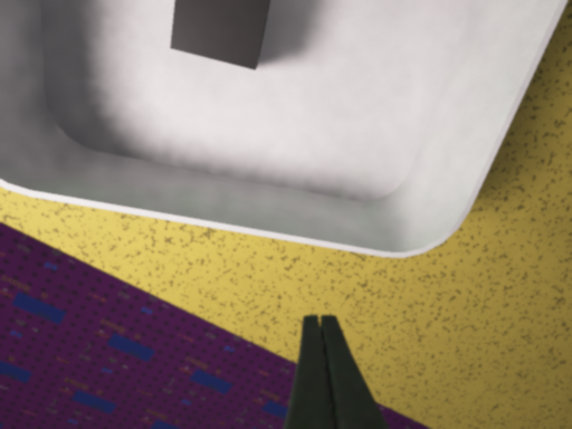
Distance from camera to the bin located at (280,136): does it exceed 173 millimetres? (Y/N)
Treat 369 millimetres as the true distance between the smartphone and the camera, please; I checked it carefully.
Y
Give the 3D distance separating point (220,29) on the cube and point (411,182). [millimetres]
142 millimetres
